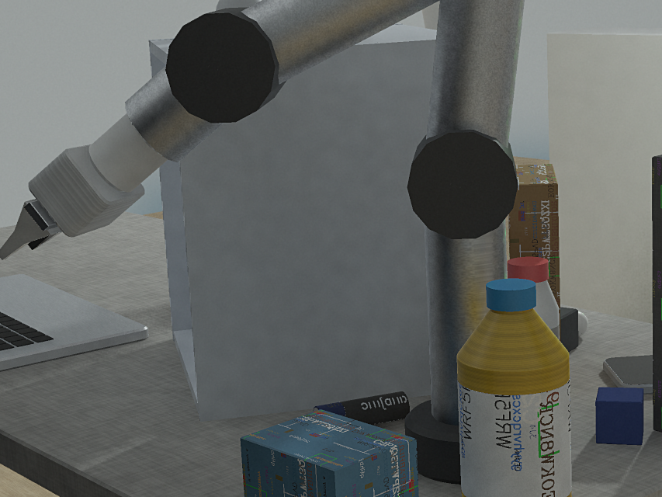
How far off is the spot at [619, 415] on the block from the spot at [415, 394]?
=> 18.7 cm
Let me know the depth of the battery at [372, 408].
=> 102.1 cm
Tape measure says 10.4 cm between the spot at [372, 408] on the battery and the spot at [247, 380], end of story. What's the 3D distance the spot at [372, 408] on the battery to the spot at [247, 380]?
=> 10.4 cm
